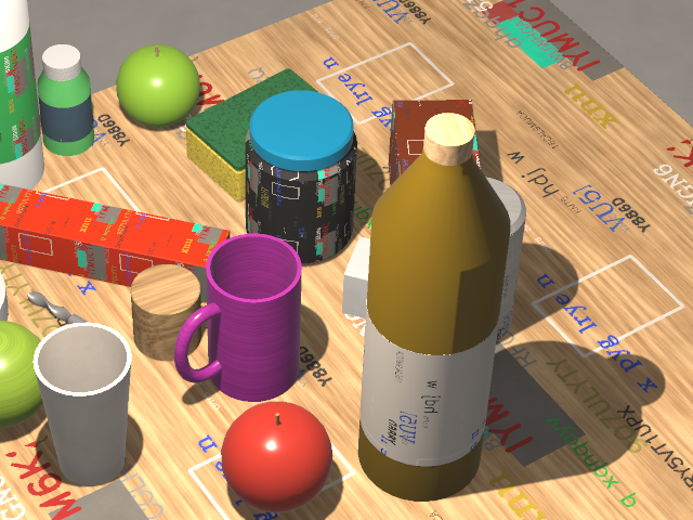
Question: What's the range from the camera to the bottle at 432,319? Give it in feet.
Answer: About 4.1 feet.

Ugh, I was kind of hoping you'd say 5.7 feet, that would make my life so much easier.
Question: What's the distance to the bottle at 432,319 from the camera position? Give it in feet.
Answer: Around 4.1 feet.

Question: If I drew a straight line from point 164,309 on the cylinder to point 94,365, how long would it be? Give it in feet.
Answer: Roughly 0.3 feet.

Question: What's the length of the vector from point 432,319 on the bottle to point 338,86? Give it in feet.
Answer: Roughly 1.6 feet in a straight line.

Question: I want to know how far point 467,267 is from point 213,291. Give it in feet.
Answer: My estimate is 0.8 feet.

